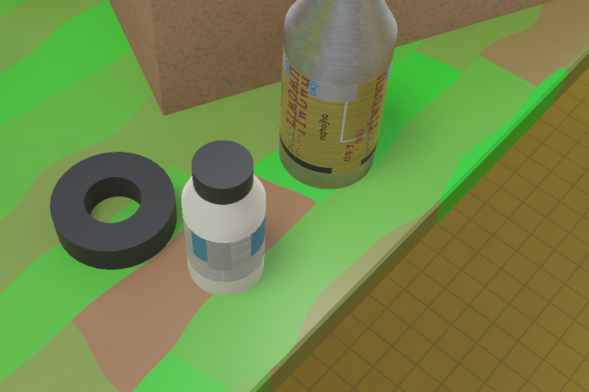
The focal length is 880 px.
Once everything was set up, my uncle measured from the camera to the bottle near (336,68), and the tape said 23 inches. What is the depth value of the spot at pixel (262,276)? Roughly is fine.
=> about 25 inches
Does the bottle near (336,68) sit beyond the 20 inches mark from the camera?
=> yes
